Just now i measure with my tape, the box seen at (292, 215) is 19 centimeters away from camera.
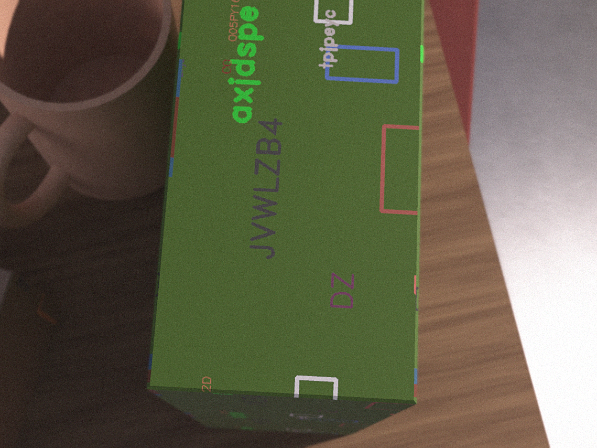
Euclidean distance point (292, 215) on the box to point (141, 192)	18 centimeters
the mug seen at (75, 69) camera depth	37 centimeters
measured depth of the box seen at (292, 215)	19 centimeters
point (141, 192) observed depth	36 centimeters
